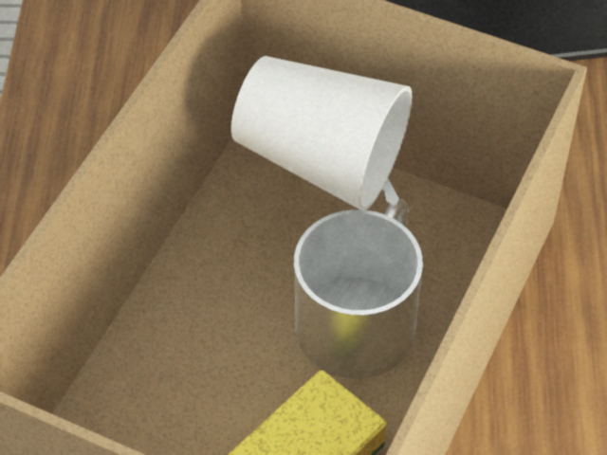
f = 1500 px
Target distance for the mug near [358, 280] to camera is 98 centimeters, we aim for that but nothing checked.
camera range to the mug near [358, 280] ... 108.5 centimeters.
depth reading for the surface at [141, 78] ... 121.2 centimeters.
